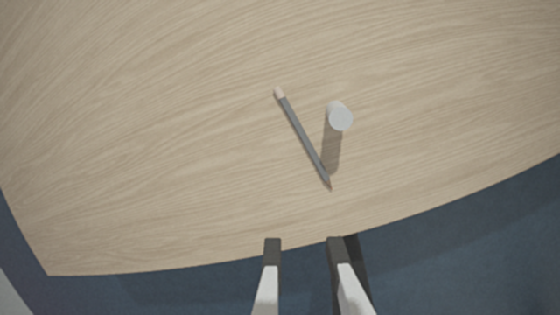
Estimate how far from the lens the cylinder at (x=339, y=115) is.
244 mm
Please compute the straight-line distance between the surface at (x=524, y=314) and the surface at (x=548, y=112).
2241 mm
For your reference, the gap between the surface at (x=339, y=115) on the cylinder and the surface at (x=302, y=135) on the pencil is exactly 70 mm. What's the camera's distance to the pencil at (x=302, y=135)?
305 mm
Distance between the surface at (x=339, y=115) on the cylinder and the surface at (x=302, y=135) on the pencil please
70 mm
